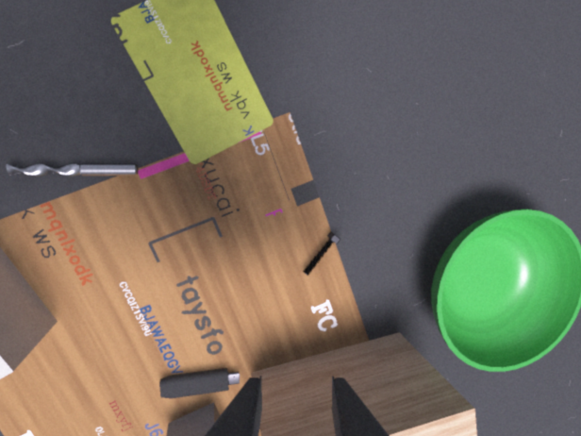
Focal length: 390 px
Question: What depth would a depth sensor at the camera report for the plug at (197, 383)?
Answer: Approximately 24 cm.

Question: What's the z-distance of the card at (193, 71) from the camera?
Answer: That's 21.4 cm.

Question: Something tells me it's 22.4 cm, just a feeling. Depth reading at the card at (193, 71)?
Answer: Looks like 21.4 cm.

